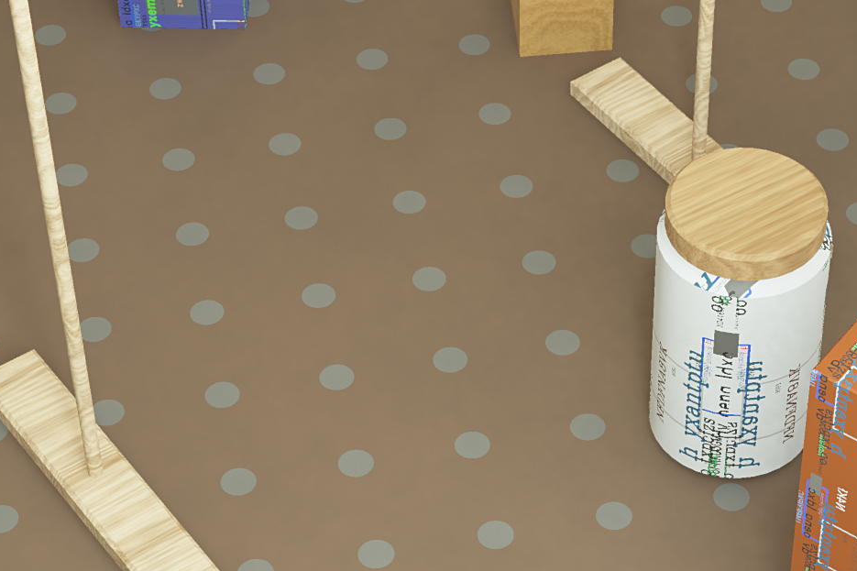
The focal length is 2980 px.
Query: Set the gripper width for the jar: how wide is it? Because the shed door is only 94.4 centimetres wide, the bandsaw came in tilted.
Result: Probably around 6.9 centimetres.
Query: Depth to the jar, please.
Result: Somewhere near 119.8 centimetres.
